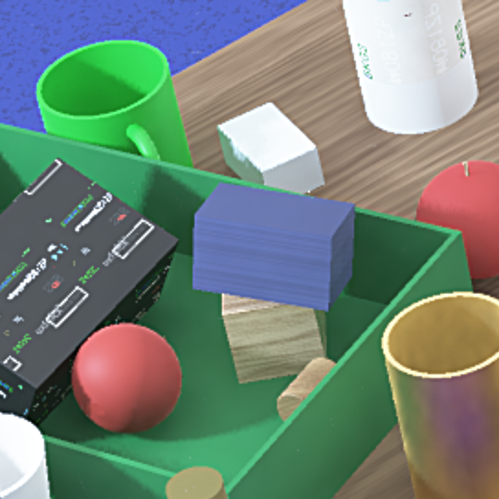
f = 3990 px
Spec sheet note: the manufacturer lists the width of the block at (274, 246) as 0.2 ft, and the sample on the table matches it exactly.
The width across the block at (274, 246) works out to 0.2 ft.
